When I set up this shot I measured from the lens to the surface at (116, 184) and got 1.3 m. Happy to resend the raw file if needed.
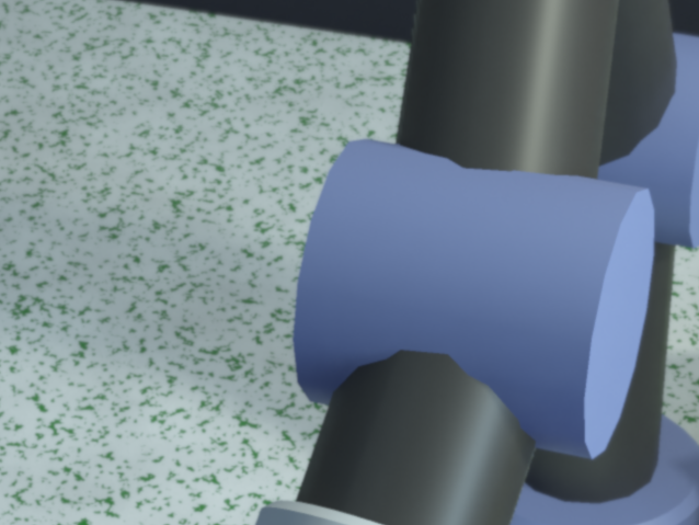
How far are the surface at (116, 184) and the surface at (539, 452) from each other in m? approx. 0.323 m
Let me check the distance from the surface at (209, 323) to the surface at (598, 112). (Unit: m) approx. 0.452 m
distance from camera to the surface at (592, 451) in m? approx. 0.746 m
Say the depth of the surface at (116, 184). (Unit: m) 1.3 m
